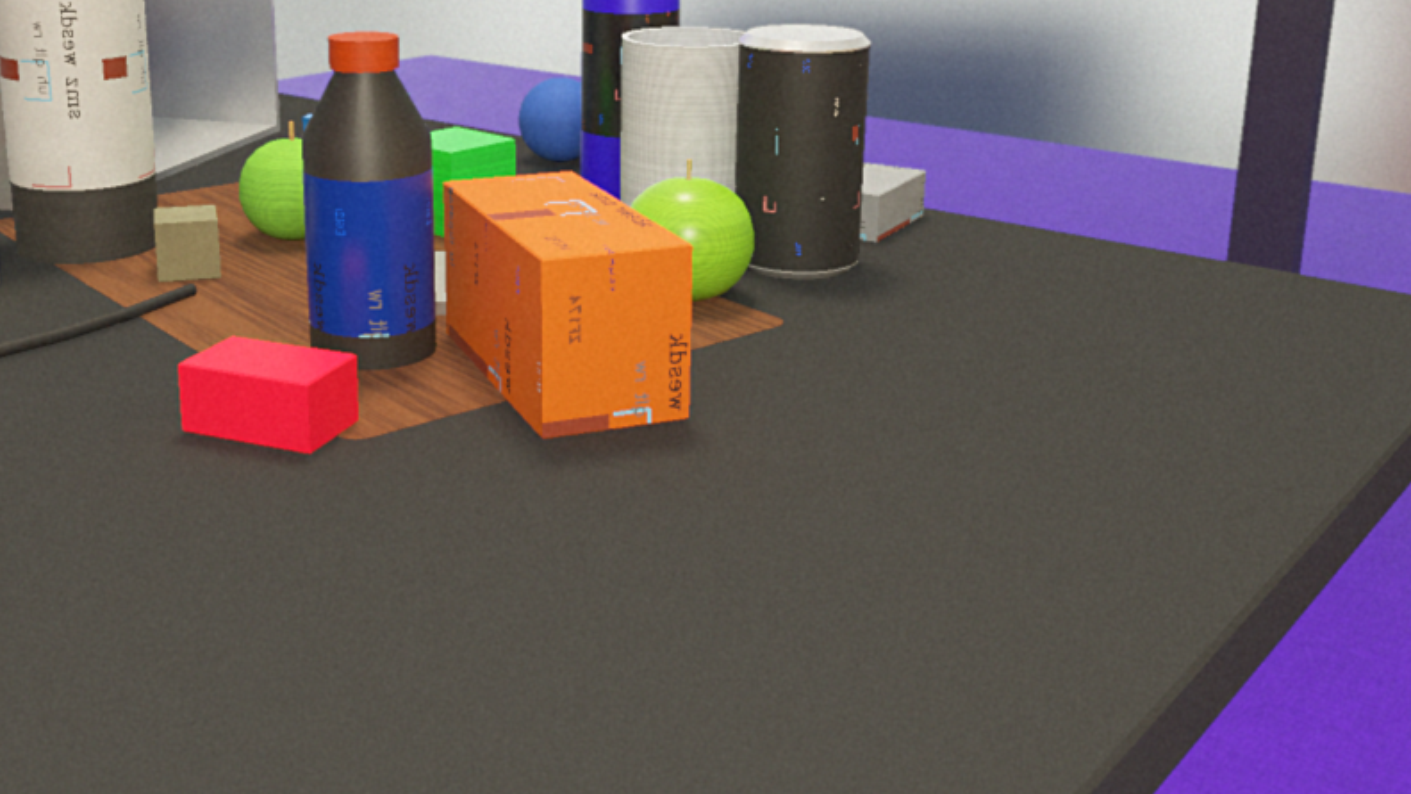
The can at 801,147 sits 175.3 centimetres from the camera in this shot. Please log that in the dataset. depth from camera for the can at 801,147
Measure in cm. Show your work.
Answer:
Distance = 175.3 cm, as given
No estimate is needed, so the answer is 175.3 cm.
